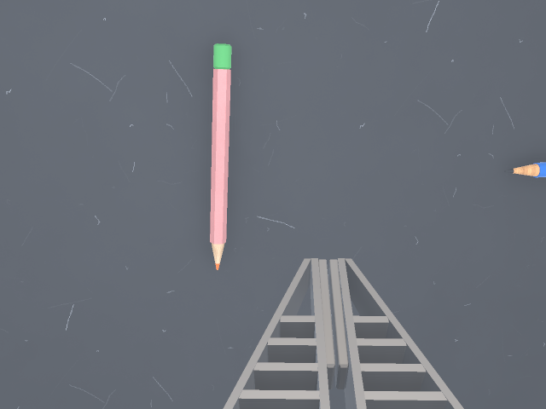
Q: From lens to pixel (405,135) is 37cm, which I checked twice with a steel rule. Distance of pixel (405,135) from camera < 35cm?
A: no
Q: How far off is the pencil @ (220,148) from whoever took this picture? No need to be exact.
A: 34cm
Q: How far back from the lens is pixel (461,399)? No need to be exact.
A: 44cm
